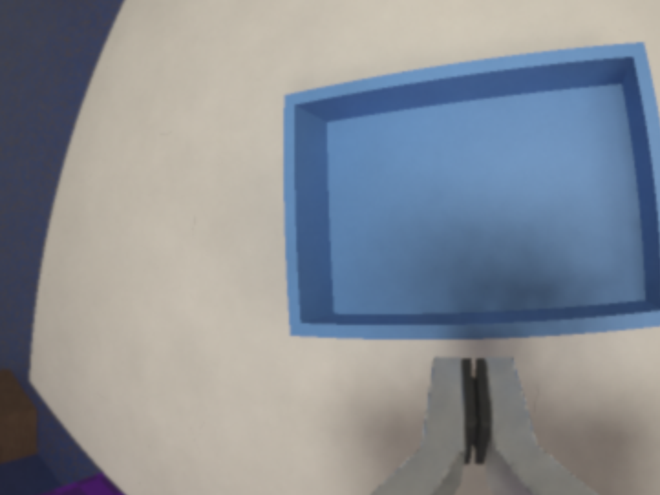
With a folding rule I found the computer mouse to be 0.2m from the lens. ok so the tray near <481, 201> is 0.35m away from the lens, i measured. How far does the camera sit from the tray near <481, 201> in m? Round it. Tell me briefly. That's 0.35m.
